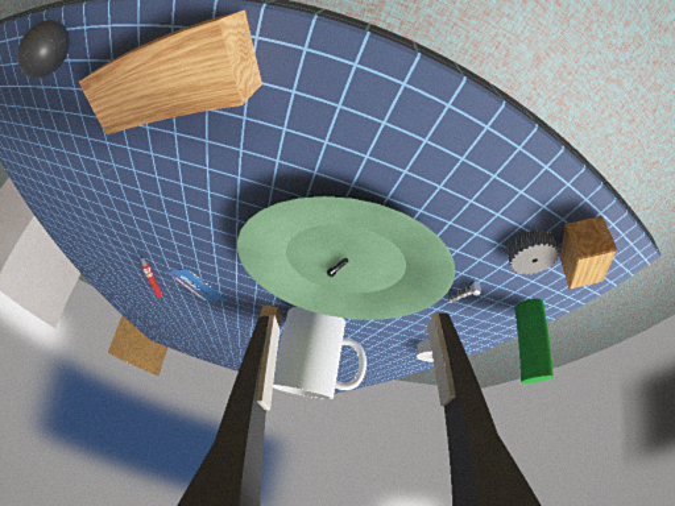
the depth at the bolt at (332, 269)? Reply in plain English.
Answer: The distance from the camera to the bolt at (332, 269) is 25 centimeters.
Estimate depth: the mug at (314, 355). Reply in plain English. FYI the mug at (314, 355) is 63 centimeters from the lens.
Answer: The depth at the mug at (314, 355) is 63 centimeters.
